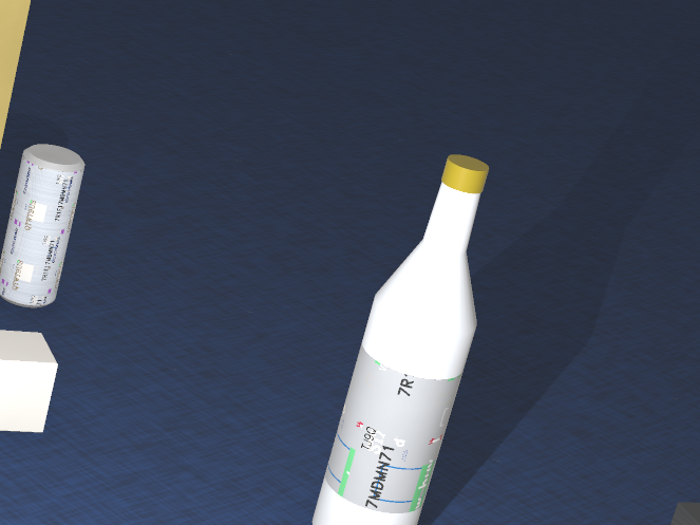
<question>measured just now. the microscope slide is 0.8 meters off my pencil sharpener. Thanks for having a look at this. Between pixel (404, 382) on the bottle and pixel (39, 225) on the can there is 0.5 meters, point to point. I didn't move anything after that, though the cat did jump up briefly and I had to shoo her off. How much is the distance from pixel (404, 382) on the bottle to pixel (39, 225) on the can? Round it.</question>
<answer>0.5 meters.</answer>
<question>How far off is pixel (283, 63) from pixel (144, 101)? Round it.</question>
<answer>0.4 meters.</answer>
